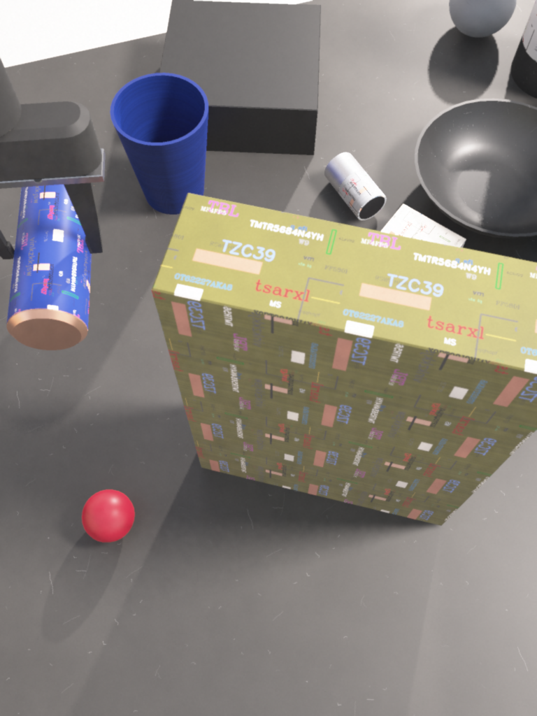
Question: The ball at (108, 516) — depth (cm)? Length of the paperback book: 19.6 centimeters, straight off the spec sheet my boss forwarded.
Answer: 52.2 centimeters

